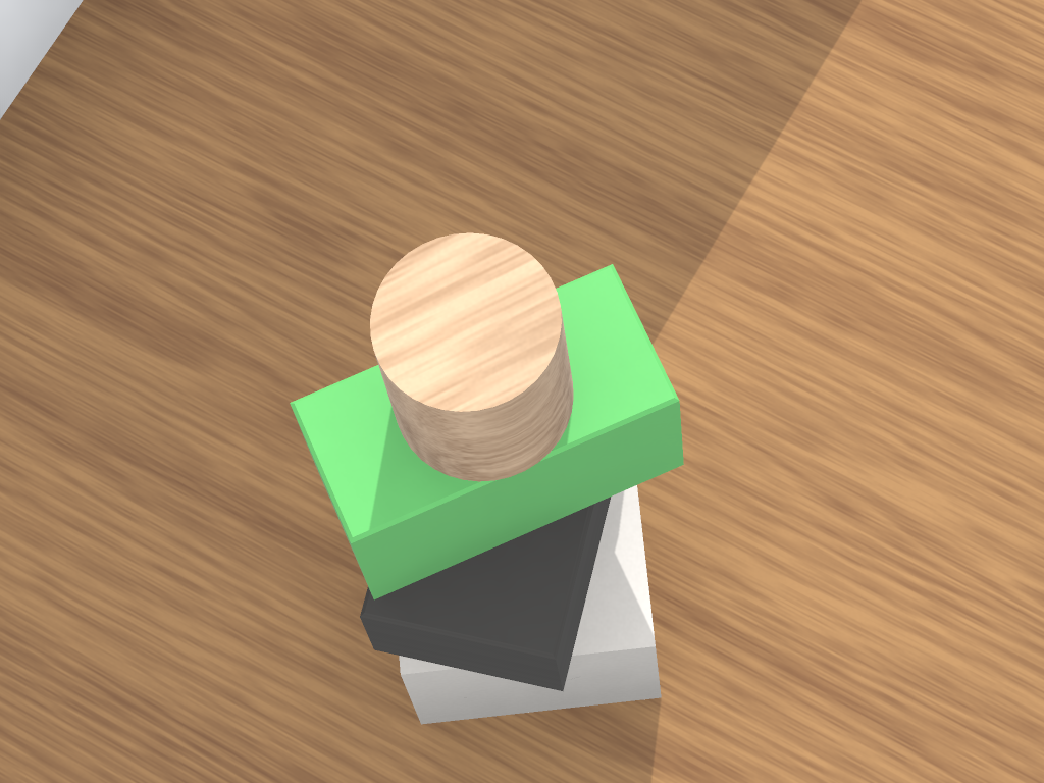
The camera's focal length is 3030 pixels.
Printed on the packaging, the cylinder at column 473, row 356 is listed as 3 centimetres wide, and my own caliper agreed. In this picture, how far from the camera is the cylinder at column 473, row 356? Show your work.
Real size ≈ 3.0 cm (given)
Endpoints: (383, 380), (564, 334)
Size in the image = √((564 - 383)² + (380 - 334)²) = 187 px
Depth = focal length × real size / size in the image = 3030 × 3.0 / 187 = 48.6 cm
